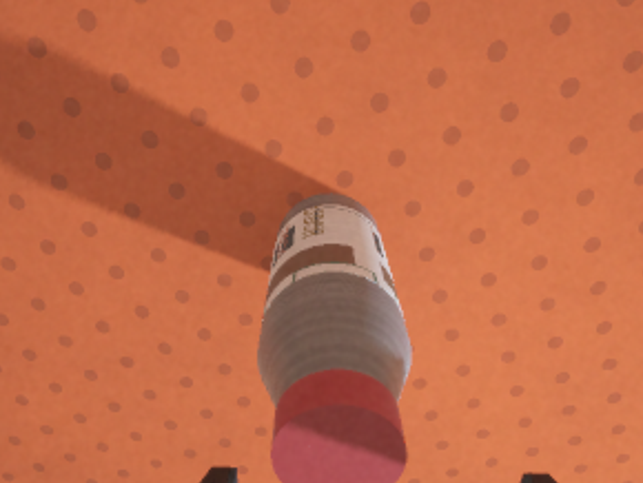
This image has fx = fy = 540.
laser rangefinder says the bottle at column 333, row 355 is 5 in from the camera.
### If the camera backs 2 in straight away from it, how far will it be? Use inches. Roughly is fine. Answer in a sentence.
That would be 7 in.

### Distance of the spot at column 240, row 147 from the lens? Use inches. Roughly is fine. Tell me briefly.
9 in.

